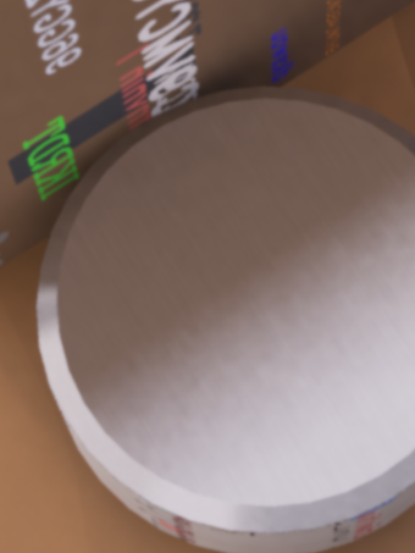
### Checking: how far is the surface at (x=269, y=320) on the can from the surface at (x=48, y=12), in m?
0.079

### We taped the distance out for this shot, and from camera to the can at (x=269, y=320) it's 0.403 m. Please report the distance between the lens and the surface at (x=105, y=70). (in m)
0.388

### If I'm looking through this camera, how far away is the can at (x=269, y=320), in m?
0.403

